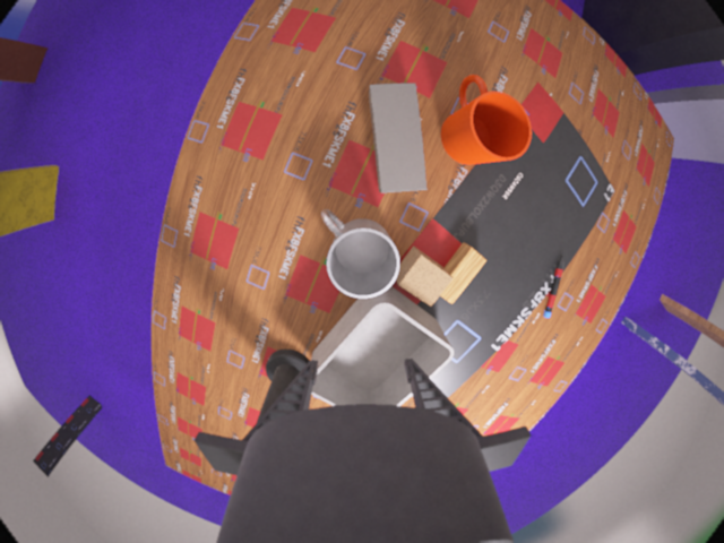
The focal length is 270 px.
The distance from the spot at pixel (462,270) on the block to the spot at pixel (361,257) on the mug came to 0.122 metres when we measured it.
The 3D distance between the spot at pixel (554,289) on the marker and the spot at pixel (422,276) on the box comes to 0.229 metres.
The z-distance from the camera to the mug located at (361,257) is 0.327 metres.
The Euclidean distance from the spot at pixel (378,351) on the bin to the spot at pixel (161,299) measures 0.345 metres.
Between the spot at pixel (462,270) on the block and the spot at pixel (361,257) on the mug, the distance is 0.122 metres.
